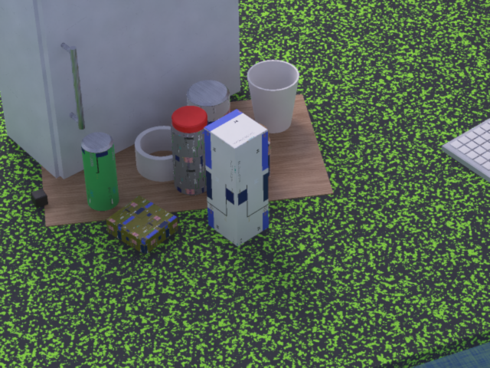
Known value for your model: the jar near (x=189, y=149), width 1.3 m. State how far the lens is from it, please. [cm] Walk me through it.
1.3 m can't be right, so I'll go by the picture.
Physical size ≈ 5.4 cm
Edges: (172, 150), (204, 150)
Size in pixels = 204 - 172 = 32 px
Focal length ≈ 1440 px
Distance = focal length × physical size / size in pixels = 1440 × 5.4 / 32 = 243.0 cm
